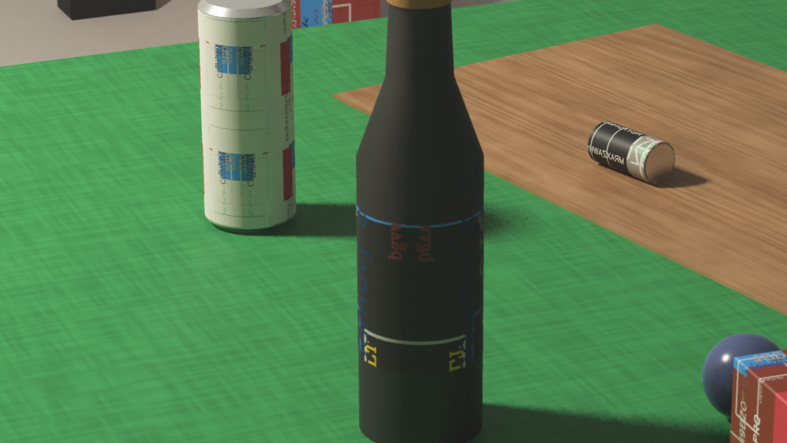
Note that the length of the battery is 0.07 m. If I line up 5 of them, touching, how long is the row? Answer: That comes to 0.35 m.
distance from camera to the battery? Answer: The depth is 2.02 m.
